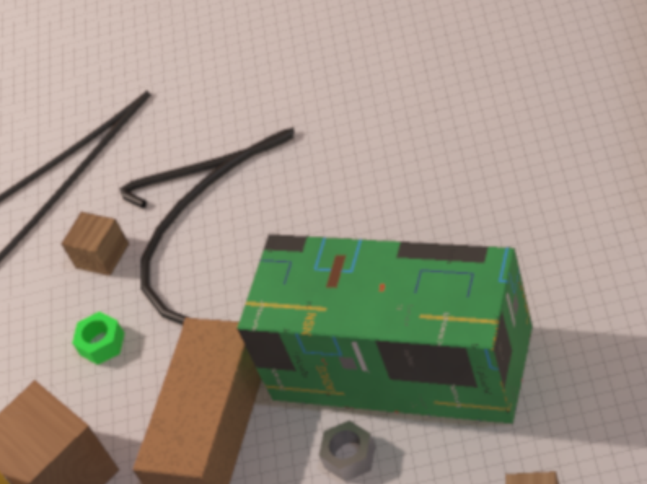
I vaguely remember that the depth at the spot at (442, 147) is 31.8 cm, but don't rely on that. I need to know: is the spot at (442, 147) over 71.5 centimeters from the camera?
Yes

